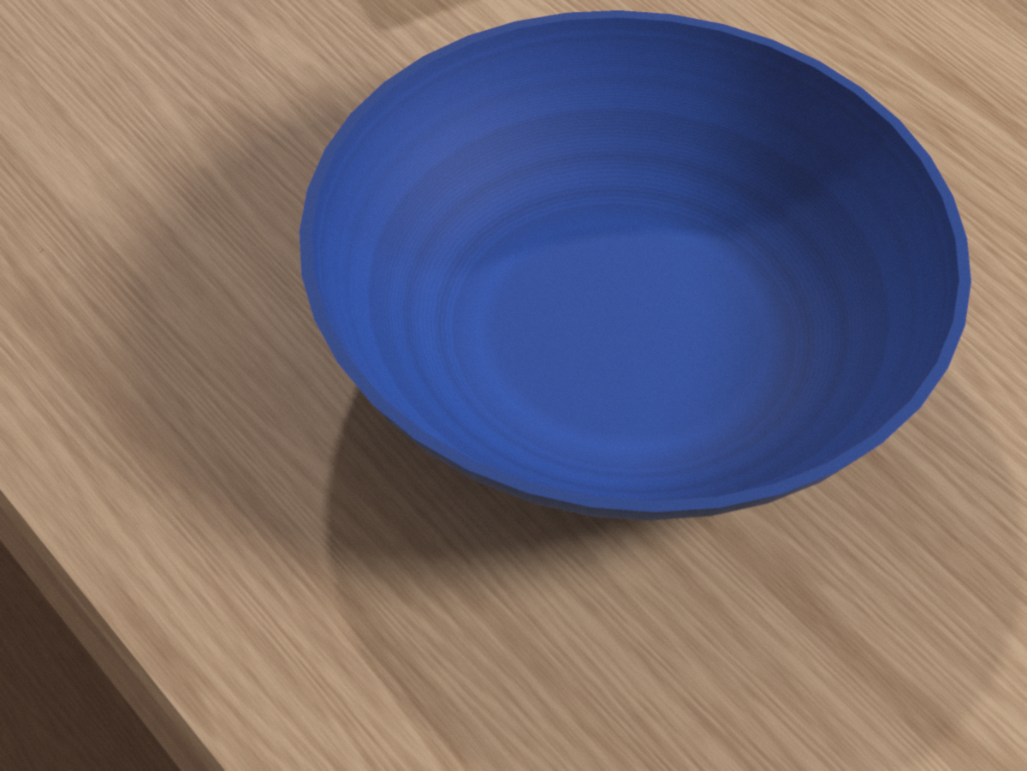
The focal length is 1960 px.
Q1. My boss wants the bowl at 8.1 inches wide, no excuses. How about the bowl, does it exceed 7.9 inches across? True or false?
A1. False

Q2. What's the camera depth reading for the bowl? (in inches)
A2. Approx. 20.9 inches

